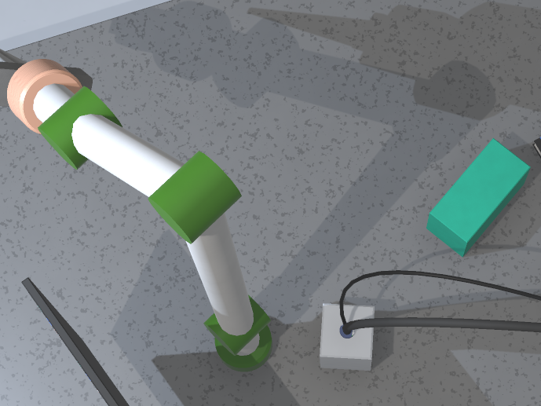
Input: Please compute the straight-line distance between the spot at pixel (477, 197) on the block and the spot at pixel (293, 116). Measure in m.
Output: 0.27 m
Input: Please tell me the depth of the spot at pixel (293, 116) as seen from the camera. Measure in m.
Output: 1.95 m
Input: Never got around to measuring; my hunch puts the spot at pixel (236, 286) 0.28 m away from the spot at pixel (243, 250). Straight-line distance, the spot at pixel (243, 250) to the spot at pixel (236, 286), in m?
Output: 0.39 m
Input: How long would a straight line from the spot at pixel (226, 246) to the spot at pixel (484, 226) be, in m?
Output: 0.57 m
